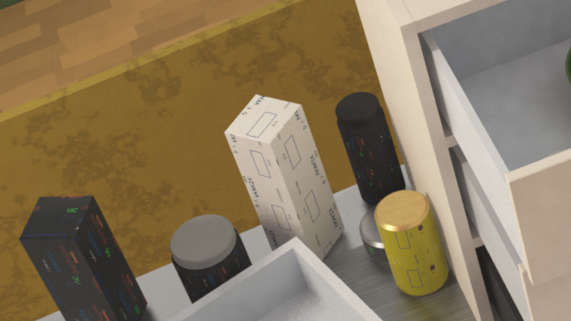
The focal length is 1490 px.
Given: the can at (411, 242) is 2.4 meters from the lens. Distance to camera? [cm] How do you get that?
Distance from the camera: about 240.0 cm (as stated)
Answer: 240.0 cm
